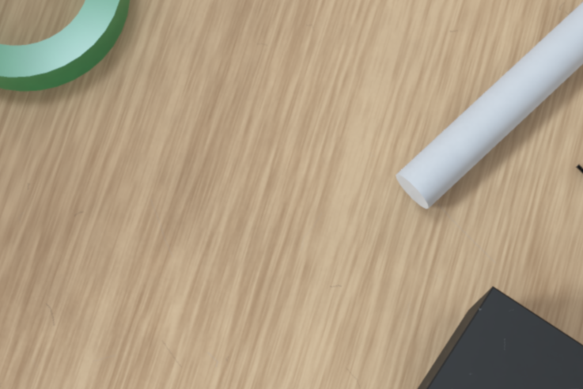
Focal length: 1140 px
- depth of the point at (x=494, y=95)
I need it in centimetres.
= 60
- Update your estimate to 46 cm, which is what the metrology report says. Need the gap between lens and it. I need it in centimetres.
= 46
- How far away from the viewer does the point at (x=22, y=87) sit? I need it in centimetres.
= 47.9
